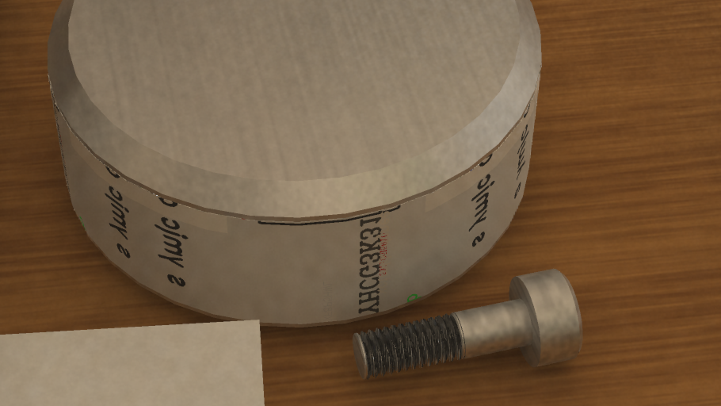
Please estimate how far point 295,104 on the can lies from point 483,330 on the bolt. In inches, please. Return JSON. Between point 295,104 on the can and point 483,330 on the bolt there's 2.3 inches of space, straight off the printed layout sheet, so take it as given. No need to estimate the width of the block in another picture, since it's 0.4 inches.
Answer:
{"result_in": 2.3}
